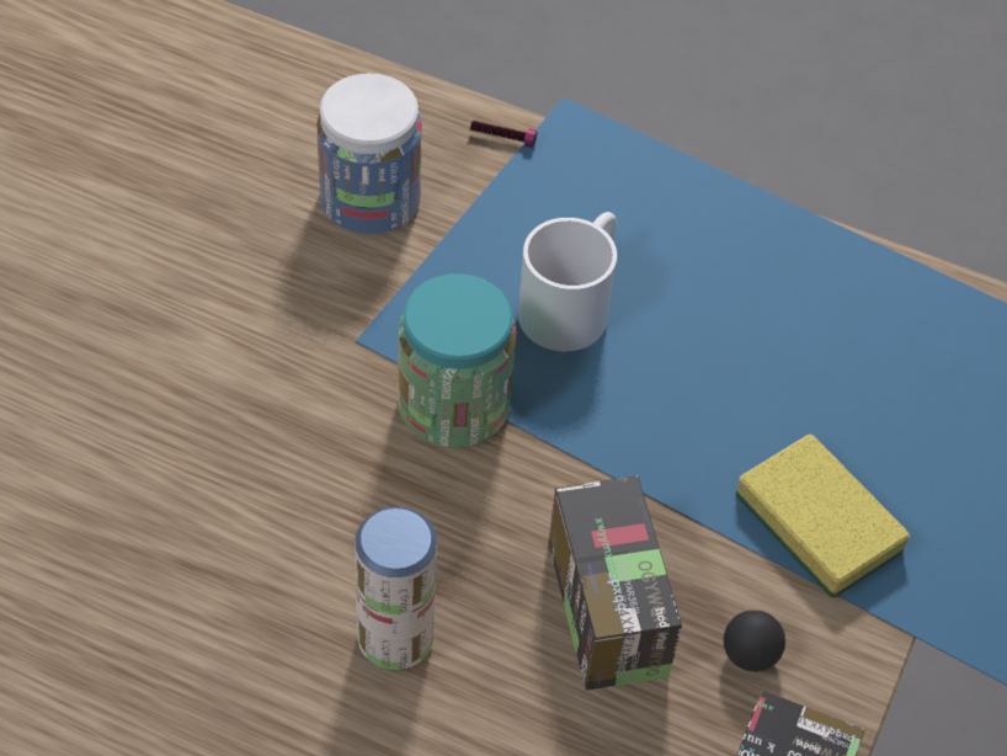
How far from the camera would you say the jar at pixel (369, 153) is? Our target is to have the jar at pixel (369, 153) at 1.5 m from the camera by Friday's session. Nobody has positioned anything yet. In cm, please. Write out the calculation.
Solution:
Real size: about 8.0 cm
Opposite edges: (318, 153), (420, 153)
Size in pixels = 420 - 318 = 102 px
Focal length: about 1890 px
Distance from the camera = focal length * real size / size in pixels = 1890 * 8.0 / 102 = 148.2 cm
